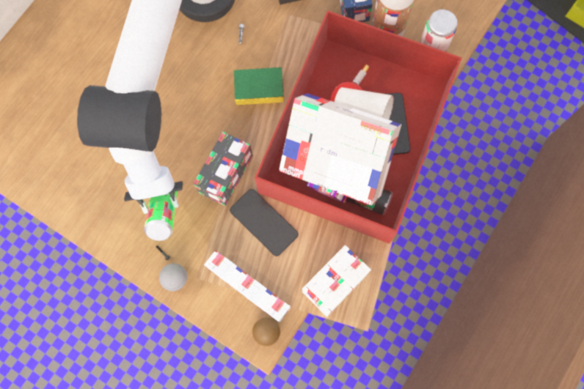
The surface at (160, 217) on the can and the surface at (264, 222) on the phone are 24 centimeters apart.
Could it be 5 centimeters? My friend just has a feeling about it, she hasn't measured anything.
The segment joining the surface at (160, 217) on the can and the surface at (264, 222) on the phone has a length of 24 centimeters.
